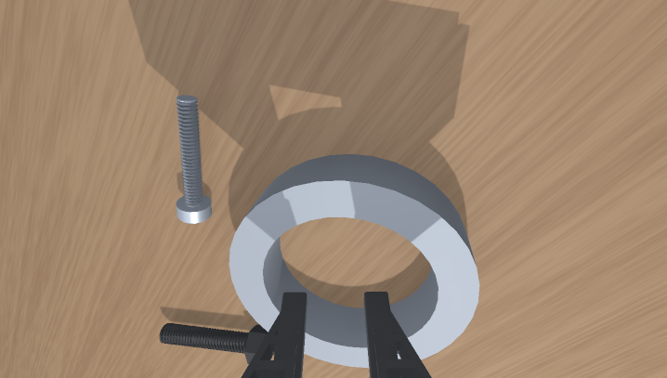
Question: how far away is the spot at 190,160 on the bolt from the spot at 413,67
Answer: 10 cm

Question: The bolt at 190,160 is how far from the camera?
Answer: 14 cm

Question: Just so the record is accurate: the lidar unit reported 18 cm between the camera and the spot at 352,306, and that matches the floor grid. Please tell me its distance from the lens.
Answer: 18 cm

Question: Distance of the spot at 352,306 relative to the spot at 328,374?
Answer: 7 cm

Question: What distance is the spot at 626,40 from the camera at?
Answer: 10 cm

